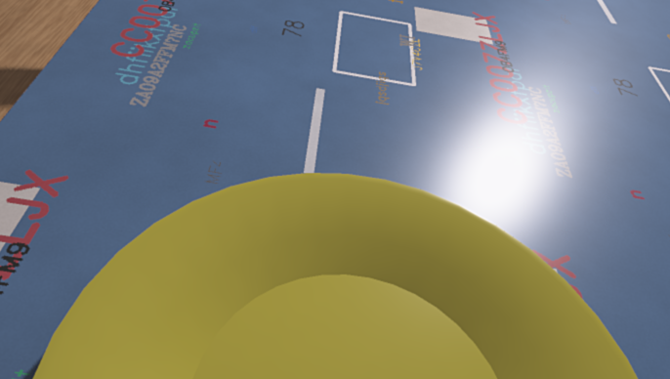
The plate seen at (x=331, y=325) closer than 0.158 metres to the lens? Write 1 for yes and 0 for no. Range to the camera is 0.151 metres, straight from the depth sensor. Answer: 1
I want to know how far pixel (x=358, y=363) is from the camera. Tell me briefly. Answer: The camera is 0.144 metres from pixel (x=358, y=363).
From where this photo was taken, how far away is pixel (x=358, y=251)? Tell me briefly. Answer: The camera is 0.167 metres from pixel (x=358, y=251).
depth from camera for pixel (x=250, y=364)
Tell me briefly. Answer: It's 0.139 metres away.
